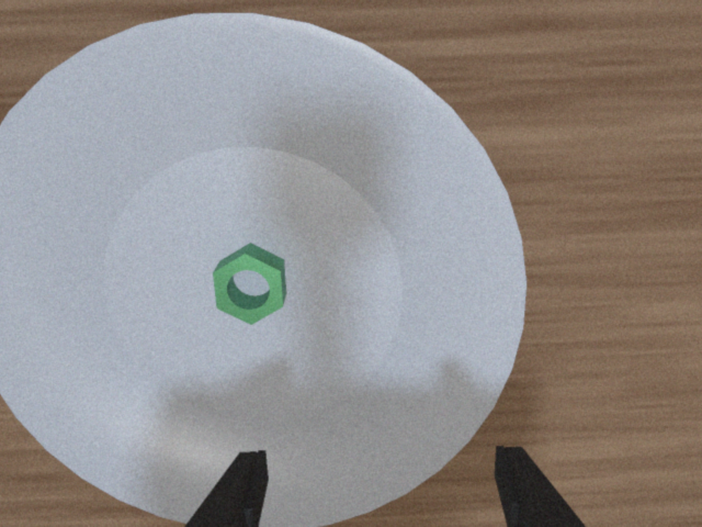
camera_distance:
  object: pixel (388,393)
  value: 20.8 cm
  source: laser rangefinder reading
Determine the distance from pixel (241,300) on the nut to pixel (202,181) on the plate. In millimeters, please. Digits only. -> 36
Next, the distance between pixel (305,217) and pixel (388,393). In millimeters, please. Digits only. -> 63
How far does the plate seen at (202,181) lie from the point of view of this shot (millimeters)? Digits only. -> 189
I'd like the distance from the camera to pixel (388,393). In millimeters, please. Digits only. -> 208
